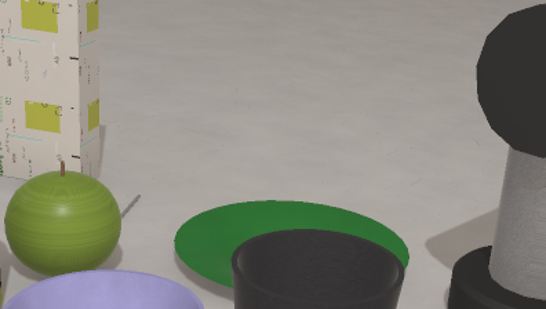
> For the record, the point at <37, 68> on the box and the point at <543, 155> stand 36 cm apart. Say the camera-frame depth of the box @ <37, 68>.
~65.5 cm
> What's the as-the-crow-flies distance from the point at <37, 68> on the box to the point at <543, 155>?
36 cm
